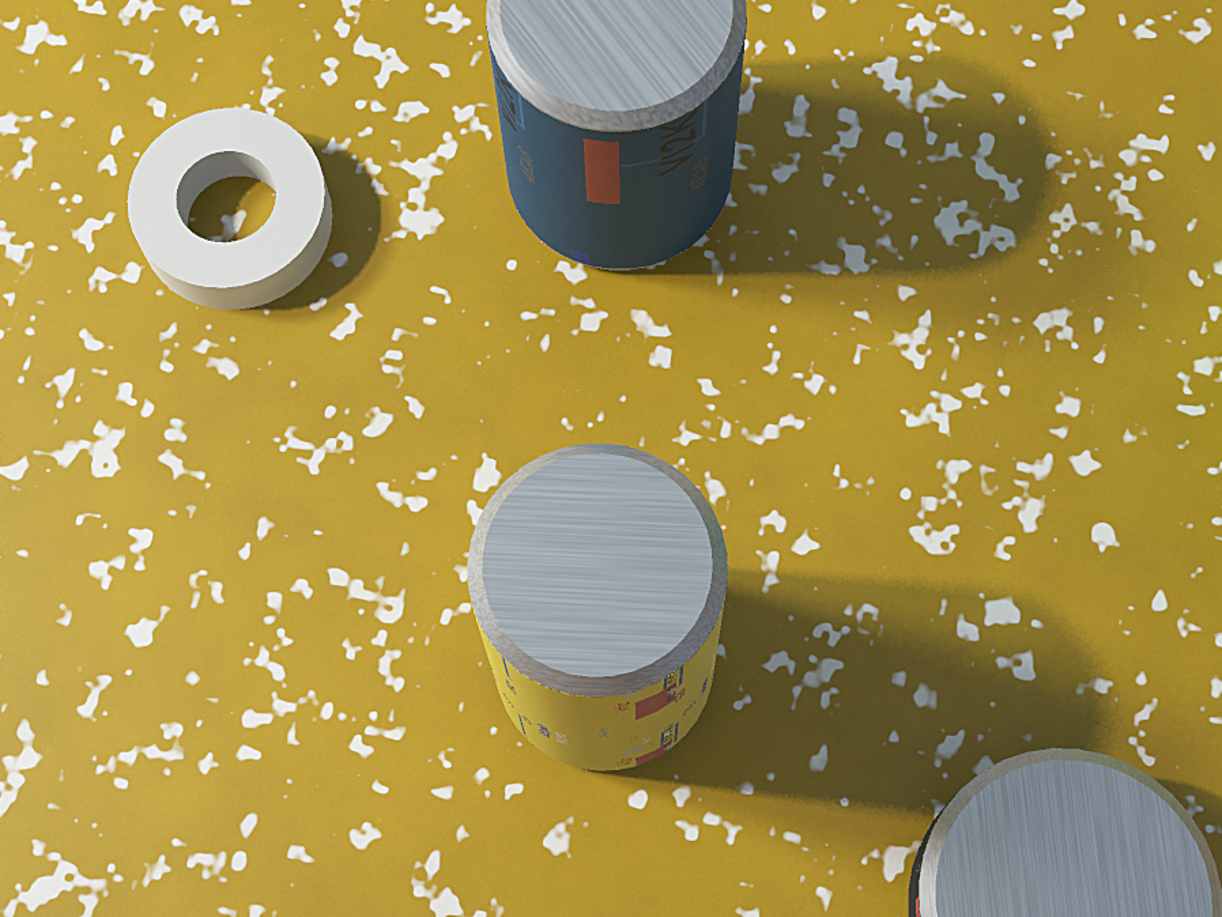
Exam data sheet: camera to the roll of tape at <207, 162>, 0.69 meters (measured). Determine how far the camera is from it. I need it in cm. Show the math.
Depth = 69.0 cm (given)
No estimate is needed, so the answer is 69.0 cm.
